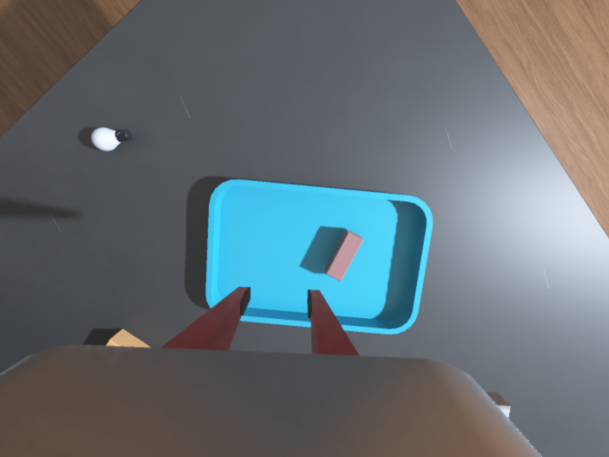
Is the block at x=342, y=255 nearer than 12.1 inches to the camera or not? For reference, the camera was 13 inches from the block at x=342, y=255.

no

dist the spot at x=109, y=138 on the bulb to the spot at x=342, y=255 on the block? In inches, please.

11

